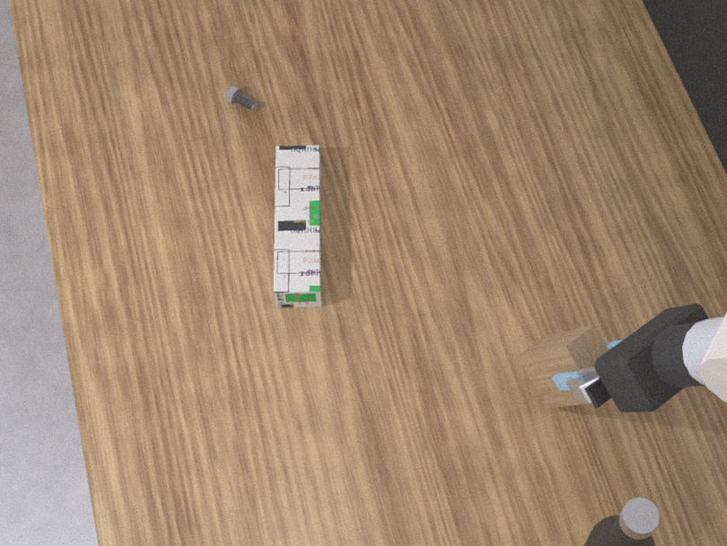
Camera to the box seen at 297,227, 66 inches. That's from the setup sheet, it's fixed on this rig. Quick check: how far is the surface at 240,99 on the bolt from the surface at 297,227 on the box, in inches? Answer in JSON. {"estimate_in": 9.9}
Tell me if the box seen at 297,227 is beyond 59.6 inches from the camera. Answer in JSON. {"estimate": true}
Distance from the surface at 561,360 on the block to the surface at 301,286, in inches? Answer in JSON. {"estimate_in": 14}
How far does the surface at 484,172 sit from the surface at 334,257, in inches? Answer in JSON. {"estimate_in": 9.9}
